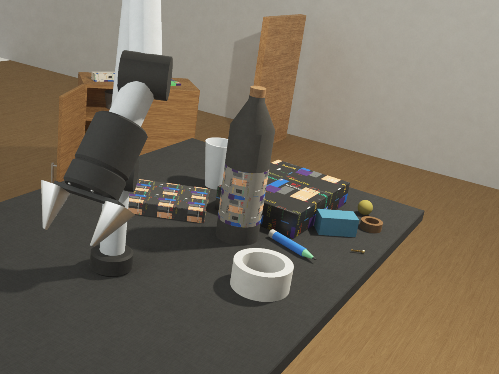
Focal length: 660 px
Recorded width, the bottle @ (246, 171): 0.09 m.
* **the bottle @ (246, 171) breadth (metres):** 0.09
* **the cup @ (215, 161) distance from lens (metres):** 1.6
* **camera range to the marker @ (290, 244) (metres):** 1.37
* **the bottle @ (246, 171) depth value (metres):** 1.3
